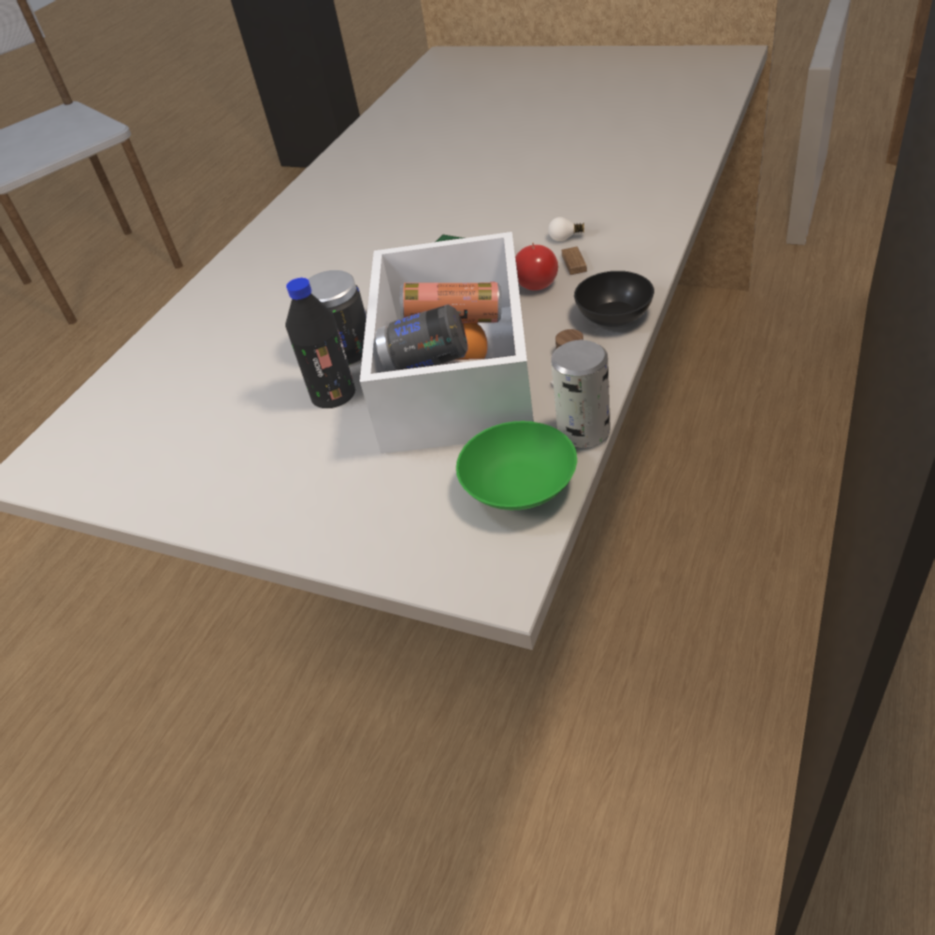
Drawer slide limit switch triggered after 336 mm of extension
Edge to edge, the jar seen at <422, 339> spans 63 mm.
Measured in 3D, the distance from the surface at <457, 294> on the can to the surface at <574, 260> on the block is 296 mm.
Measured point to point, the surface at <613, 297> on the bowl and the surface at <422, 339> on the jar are 368 mm apart.
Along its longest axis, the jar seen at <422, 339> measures 109 mm.
